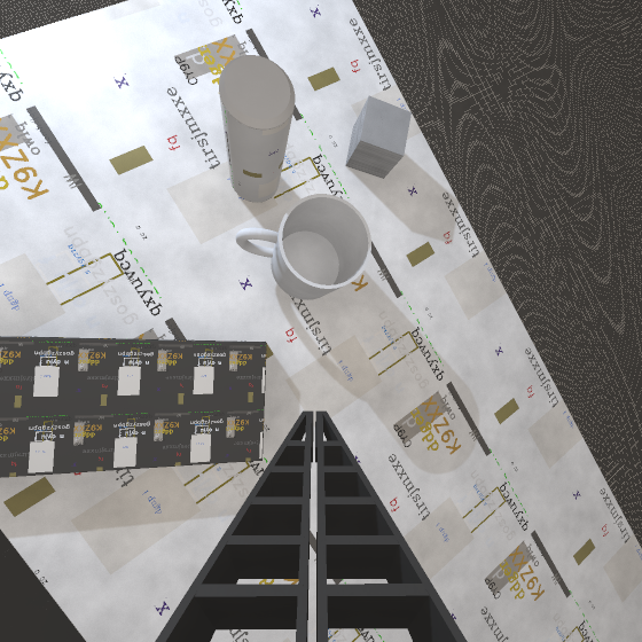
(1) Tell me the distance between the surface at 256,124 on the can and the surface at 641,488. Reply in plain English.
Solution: Roughly 206.9 centimetres.
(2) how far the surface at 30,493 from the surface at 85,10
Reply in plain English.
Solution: Around 133.6 centimetres, point to point.
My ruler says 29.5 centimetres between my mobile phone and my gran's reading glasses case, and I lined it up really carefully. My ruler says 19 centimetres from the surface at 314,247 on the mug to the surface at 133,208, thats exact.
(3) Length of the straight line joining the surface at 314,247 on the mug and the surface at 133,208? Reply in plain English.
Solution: The answer is 19 centimetres.
